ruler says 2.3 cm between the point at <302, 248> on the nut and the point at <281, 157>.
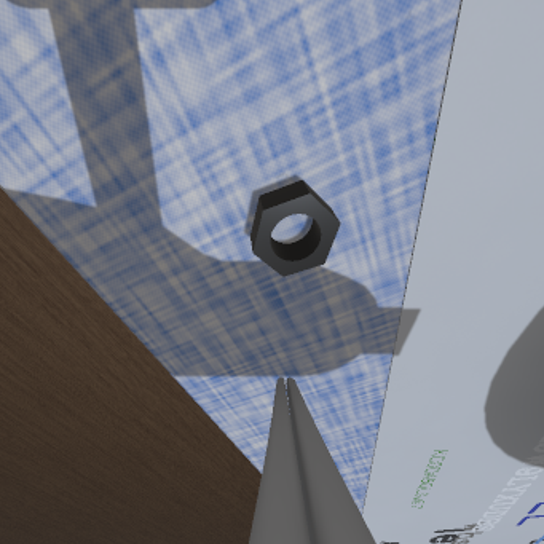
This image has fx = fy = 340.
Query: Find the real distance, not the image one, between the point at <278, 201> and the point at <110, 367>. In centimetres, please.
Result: 135.6 cm.
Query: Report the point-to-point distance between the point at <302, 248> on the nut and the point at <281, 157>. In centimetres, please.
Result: 2.3 cm.
